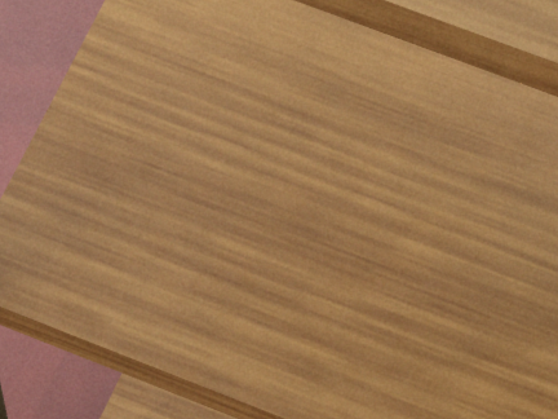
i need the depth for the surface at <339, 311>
1.098 m
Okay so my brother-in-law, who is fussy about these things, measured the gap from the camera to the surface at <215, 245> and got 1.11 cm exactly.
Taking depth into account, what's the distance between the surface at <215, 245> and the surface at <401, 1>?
0.323 m
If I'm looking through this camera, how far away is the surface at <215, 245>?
Roughly 1.11 m. The 1.11 cm figure must have the wrong number or unit.
